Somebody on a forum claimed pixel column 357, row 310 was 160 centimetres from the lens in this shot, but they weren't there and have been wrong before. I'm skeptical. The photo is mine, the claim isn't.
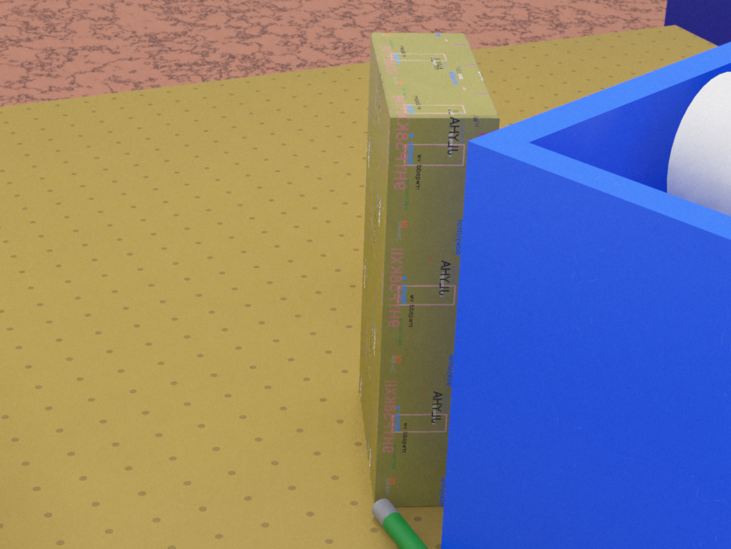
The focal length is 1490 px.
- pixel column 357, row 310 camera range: 73 centimetres
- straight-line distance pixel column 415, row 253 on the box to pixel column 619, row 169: 8 centimetres
